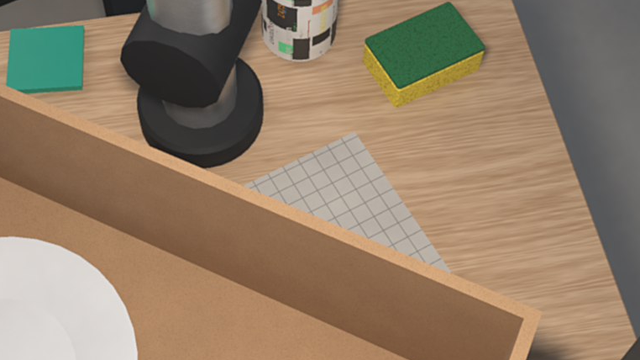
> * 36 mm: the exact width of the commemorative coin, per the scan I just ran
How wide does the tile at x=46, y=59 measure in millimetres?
Around 74 mm
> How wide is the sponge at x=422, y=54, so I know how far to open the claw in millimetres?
Around 73 mm
